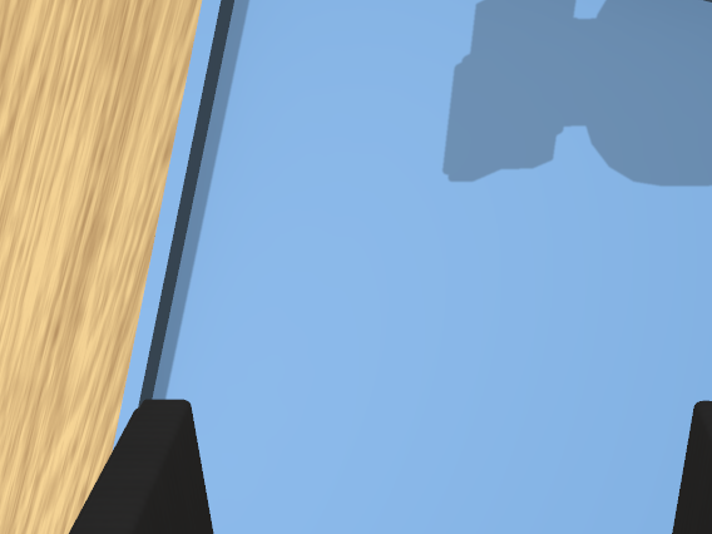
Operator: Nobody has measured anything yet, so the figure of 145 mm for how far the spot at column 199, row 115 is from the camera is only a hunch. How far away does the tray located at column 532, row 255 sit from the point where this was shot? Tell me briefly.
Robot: Around 194 mm.
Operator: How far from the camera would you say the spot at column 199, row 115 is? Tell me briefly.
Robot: Somewhere near 186 mm.
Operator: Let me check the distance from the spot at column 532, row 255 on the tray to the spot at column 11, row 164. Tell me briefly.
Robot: About 128 mm apart.
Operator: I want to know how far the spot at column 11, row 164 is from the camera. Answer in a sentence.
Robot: I'd say 204 mm.
